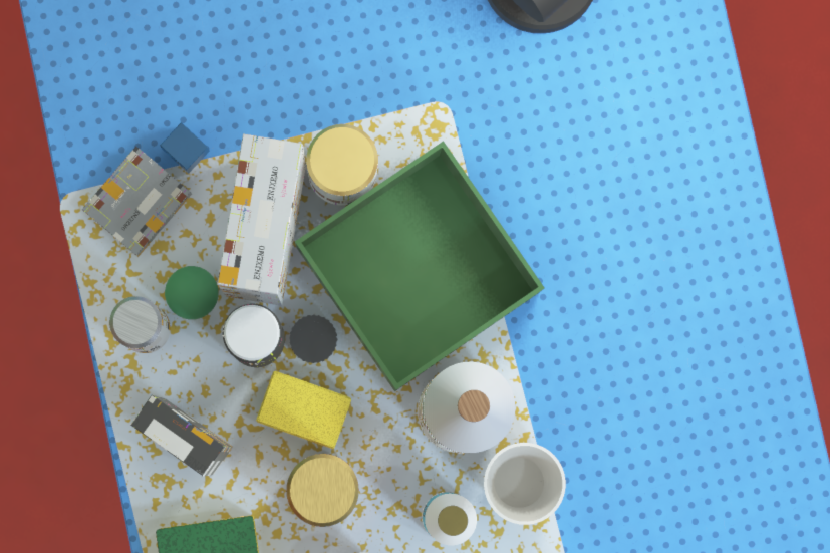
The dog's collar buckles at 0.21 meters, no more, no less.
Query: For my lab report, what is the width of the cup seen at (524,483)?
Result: 0.08 meters
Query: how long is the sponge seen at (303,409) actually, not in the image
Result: 0.09 meters
